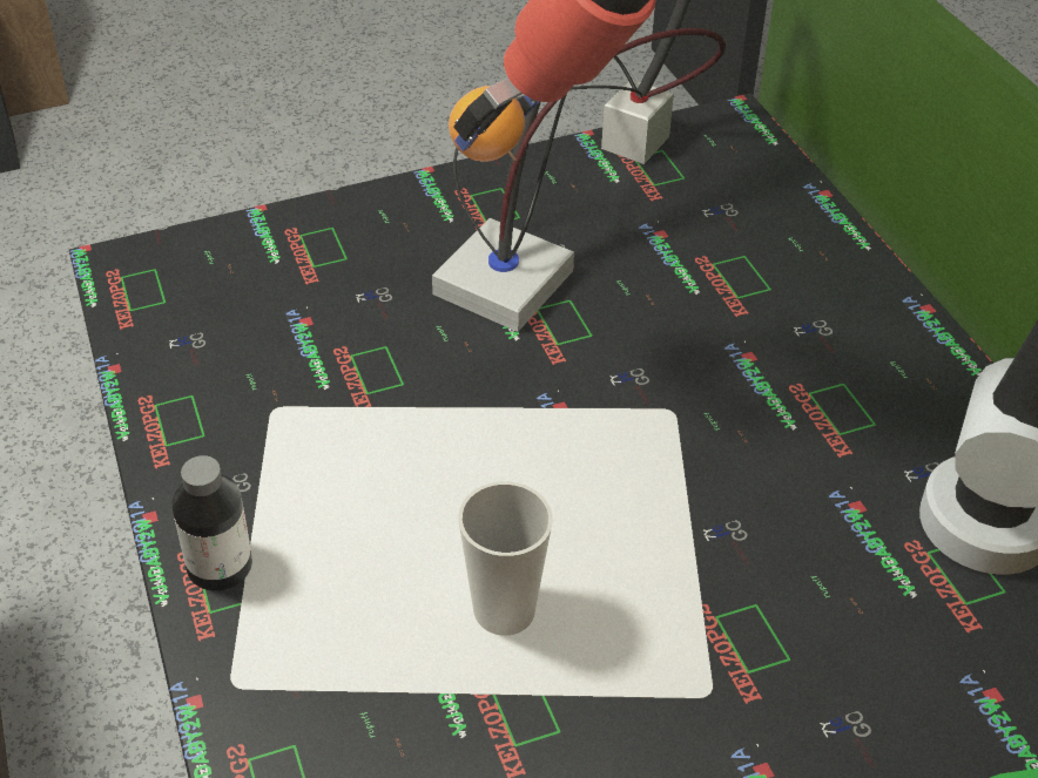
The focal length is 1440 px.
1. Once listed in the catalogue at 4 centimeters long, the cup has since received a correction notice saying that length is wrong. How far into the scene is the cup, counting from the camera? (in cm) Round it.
106 centimeters
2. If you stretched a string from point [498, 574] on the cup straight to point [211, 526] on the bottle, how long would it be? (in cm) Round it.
23 centimeters
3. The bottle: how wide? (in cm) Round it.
5 centimeters
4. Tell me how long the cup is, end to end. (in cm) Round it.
12 centimeters
